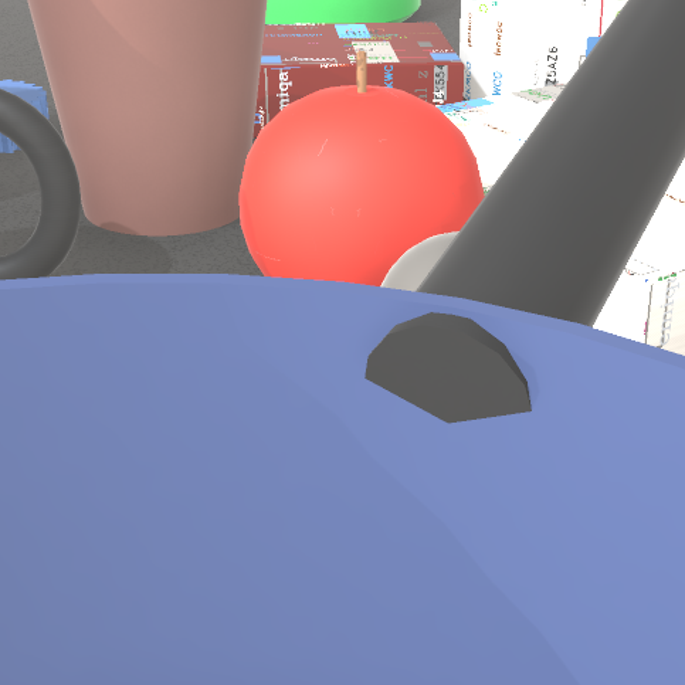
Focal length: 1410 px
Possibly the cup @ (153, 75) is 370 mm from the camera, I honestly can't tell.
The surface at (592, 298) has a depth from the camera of 182 mm.
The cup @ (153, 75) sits 429 mm from the camera.
